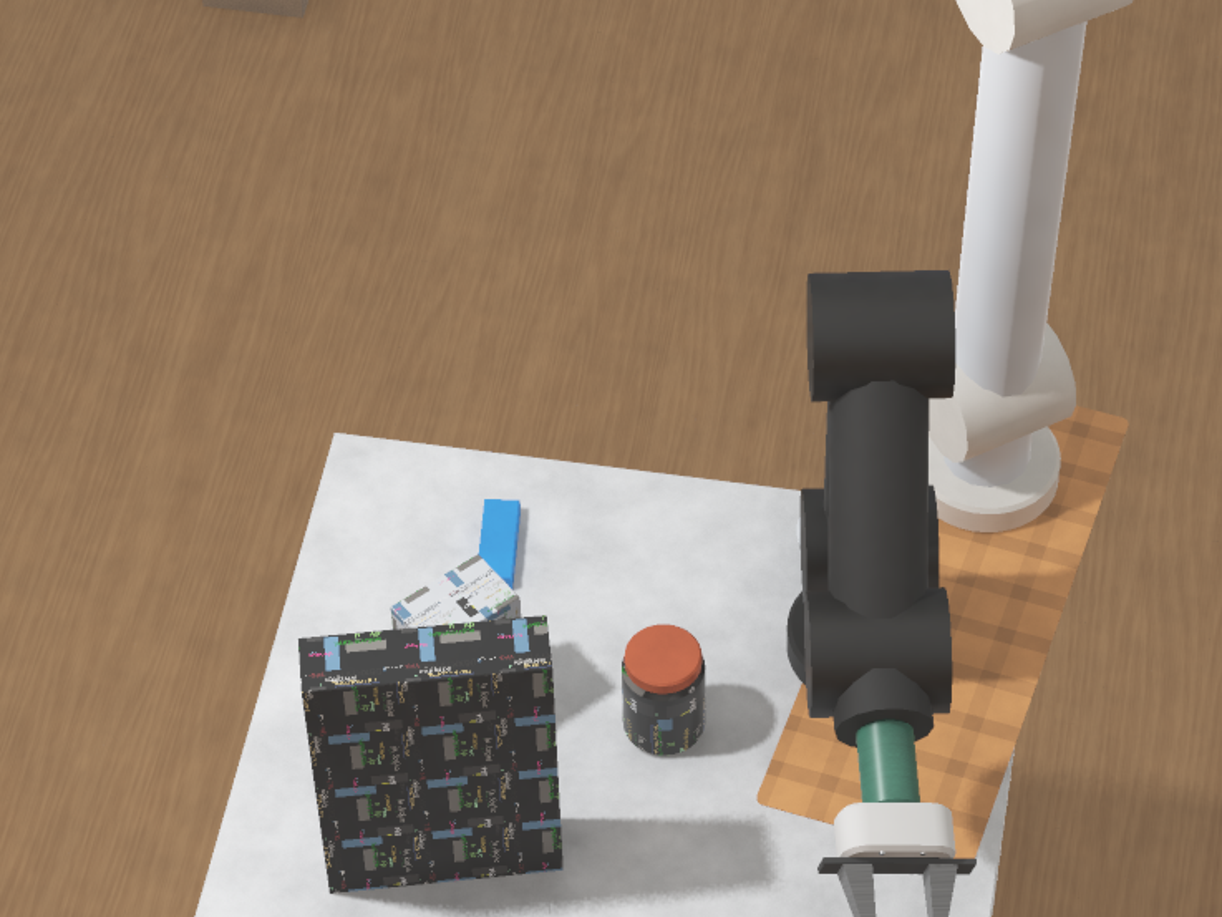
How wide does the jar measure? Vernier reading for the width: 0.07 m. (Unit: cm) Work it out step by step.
Actual size ≈ 7.0 cm (your figure)
No estimate is needed, so the answer is 7.0 cm.
